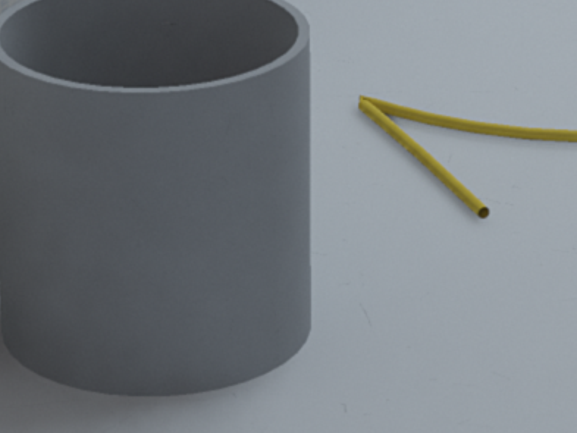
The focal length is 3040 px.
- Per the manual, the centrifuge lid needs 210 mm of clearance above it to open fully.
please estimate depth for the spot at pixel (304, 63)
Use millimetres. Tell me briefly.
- About 796 millimeters.
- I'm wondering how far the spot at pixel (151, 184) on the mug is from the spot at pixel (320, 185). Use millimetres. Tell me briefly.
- I'd say 156 millimeters.
